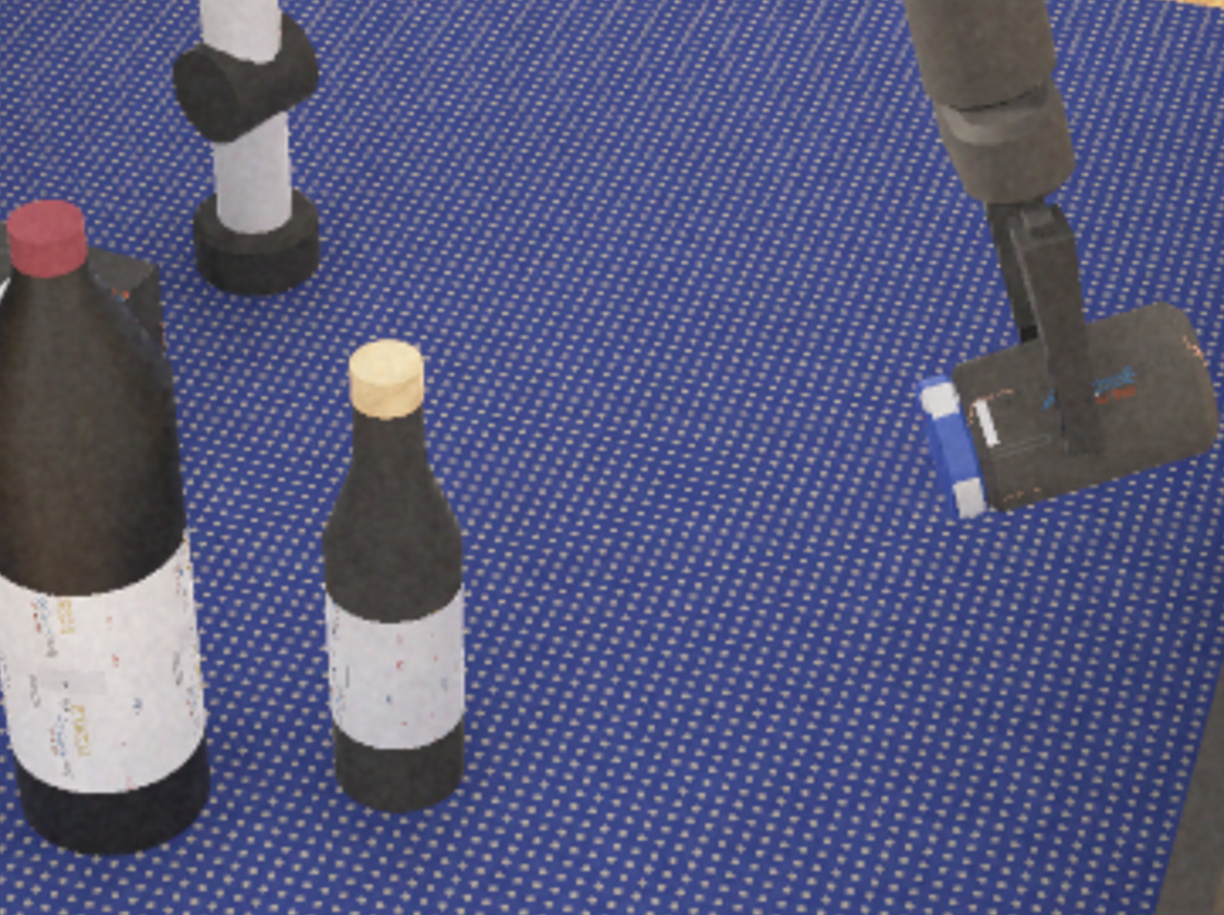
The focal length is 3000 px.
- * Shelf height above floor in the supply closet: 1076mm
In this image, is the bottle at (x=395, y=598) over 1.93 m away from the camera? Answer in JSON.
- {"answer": false}
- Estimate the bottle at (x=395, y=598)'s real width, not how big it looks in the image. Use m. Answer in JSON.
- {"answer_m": 0.06}
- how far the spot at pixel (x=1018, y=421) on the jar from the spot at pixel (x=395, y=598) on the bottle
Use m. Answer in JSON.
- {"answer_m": 0.27}
